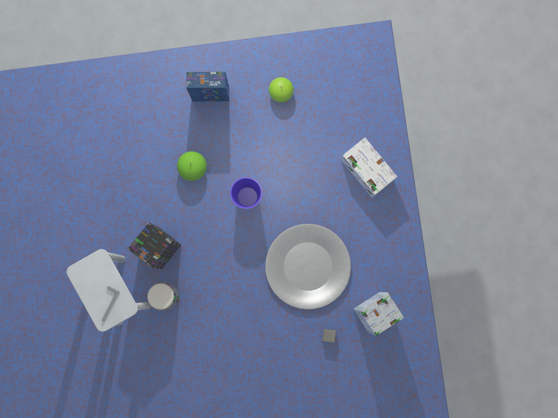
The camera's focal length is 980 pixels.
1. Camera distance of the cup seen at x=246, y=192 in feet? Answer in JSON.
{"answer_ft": 7.9}
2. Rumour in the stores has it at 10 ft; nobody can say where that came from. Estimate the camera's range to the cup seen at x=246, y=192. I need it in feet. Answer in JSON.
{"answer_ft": 7.9}
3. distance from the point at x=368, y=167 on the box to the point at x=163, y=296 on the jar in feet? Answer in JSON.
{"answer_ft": 1.9}
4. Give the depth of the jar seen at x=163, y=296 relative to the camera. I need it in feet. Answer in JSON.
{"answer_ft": 7.5}
